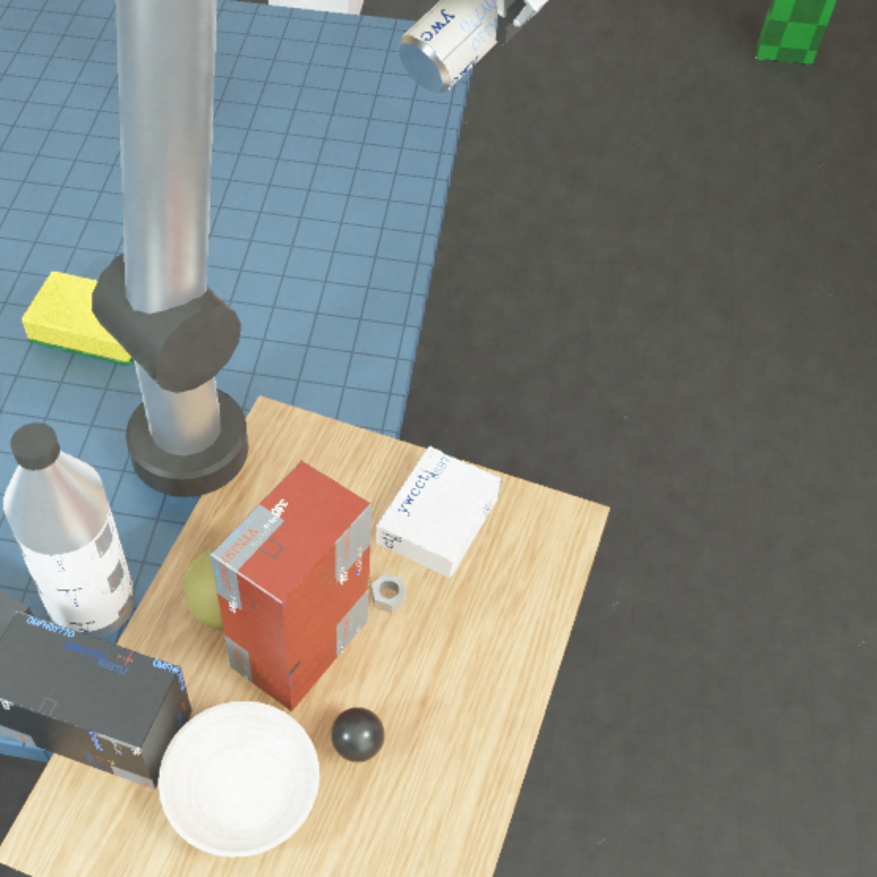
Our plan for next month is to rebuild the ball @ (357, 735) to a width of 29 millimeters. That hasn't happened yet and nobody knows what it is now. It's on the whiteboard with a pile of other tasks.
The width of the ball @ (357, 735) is 38 millimeters.
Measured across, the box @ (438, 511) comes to 72 millimeters.
